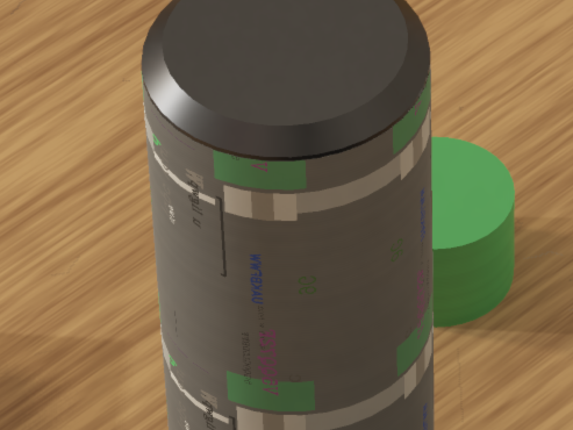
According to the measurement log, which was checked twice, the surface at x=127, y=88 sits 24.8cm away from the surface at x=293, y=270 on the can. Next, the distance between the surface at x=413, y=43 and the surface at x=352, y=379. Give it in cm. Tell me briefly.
Straight line: 9.1cm.
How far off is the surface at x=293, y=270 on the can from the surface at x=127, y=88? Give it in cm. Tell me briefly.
Straight line: 24.8cm.
